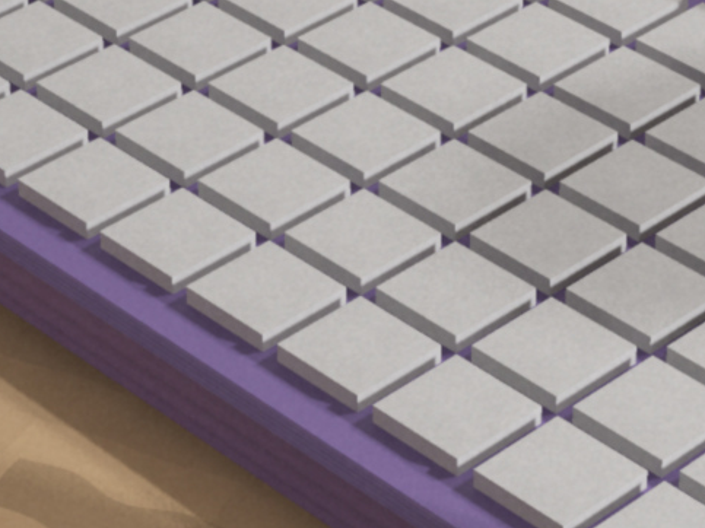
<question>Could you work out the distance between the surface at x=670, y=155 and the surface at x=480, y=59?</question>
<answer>Going straight from the surface at x=670, y=155 to the surface at x=480, y=59 covers 4 centimetres.</answer>
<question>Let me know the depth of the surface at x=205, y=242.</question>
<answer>The z-distance from the camera to the surface at x=205, y=242 is 45.3 centimetres.</answer>
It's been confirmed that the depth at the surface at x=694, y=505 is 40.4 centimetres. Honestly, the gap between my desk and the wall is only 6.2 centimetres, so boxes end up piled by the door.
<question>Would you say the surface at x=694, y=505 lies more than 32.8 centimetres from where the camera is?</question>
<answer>yes</answer>
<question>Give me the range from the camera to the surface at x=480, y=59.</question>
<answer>The depth at the surface at x=480, y=59 is 49.7 centimetres.</answer>
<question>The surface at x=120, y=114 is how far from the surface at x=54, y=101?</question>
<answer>In the real scene, the surface at x=54, y=101 and the surface at x=120, y=114 are separated by 1.2 centimetres, point to point.</answer>
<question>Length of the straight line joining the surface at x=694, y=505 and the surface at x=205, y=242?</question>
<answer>As the crow flies, the surface at x=694, y=505 to the surface at x=205, y=242 is 8.8 centimetres.</answer>
